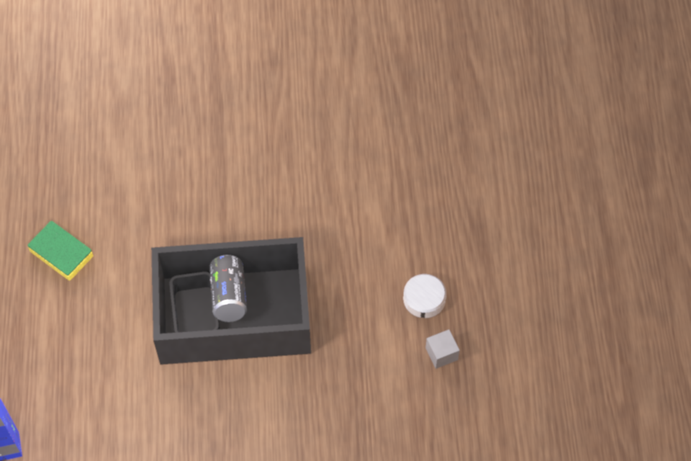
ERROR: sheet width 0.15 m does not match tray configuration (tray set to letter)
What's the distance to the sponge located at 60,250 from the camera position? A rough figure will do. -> 3.1 m
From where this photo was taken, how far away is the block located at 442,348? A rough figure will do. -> 3 m
